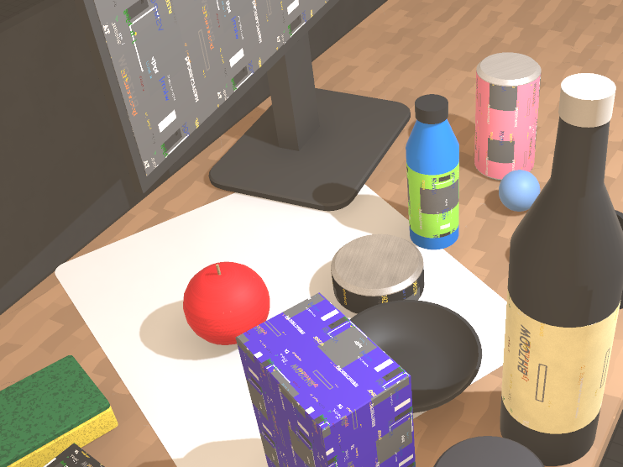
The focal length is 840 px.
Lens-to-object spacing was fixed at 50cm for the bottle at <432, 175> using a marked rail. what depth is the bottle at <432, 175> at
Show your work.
Distance = 50.0 cm (your figure)
There's nothing to calculate: the depth is 50.0 cm.
